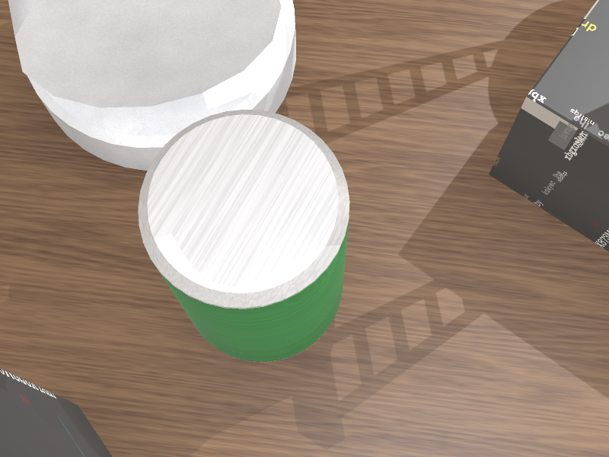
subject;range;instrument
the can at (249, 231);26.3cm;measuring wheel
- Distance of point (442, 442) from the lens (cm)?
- Roughly 33.9 cm.
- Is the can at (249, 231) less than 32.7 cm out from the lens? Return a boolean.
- True
